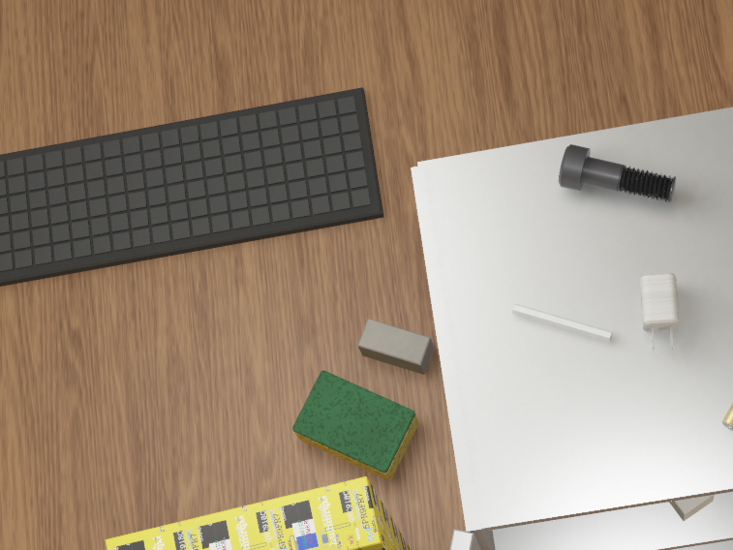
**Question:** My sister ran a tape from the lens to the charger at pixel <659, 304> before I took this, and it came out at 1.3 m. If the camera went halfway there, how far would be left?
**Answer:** 0.65 m

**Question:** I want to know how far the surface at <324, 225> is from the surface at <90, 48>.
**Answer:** 0.31 m

